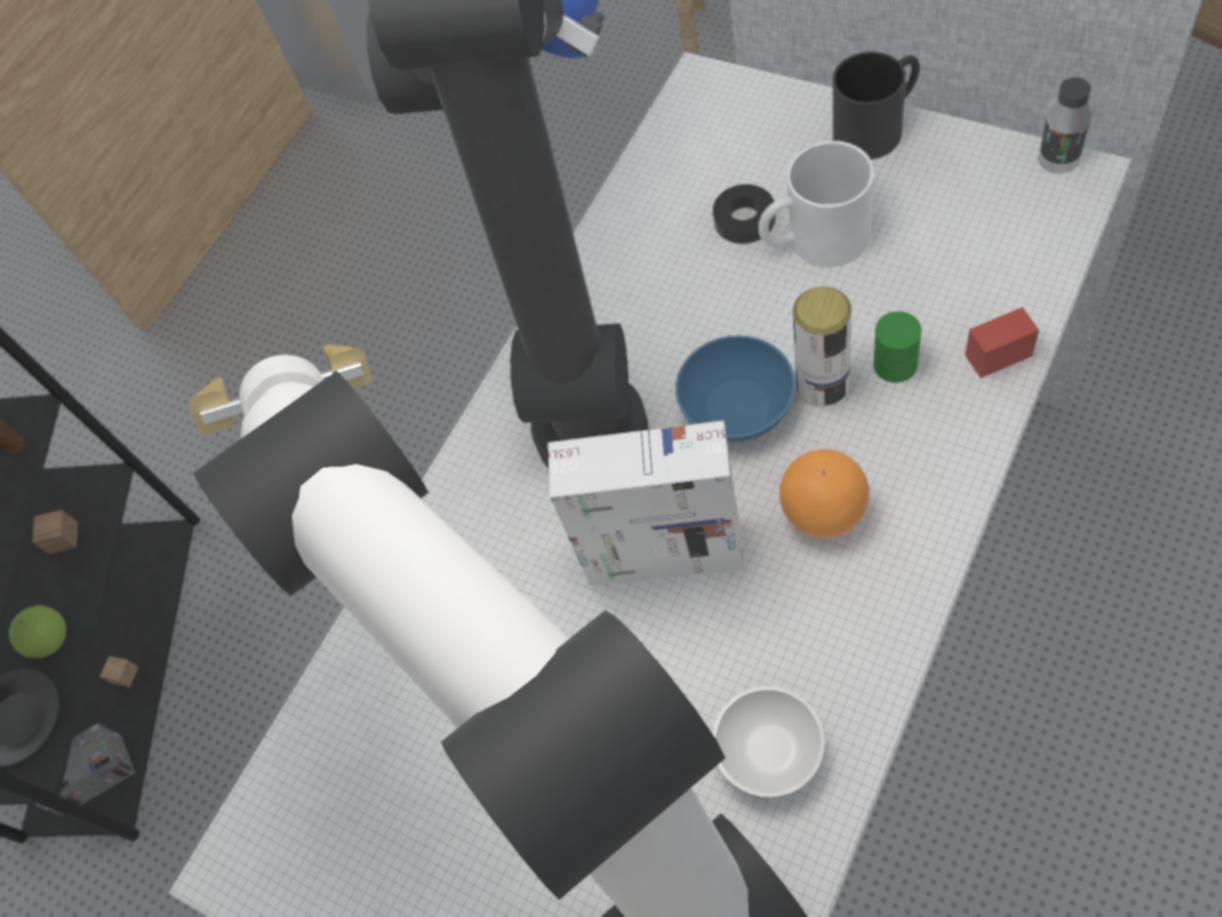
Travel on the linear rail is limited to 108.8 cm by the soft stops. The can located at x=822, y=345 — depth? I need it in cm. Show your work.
True size ≈ 5.1 cm
Edges: (794, 346), (850, 346)
Size in pixels = 850 - 794 = 56 px
Focal length ≈ 1210 px
Depth = focal length × true size / size in pixels = 1210 × 5.1 / 56 = 110.2 cm
